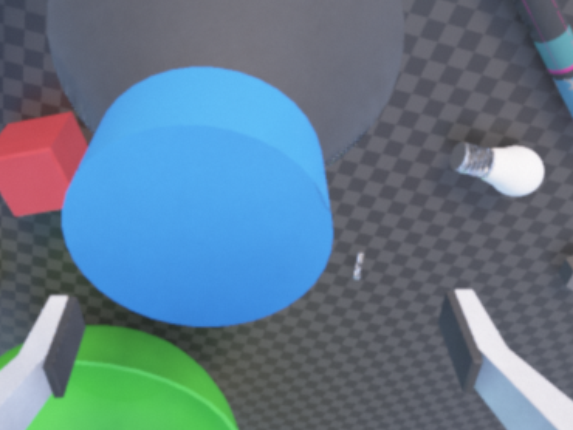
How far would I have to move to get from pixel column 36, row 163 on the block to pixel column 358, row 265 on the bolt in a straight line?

171 mm

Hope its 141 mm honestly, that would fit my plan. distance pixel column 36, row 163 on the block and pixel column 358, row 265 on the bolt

171 mm

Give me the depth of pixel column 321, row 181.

58 mm

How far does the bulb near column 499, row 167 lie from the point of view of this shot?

239 mm

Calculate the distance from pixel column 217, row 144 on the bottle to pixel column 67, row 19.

49 mm

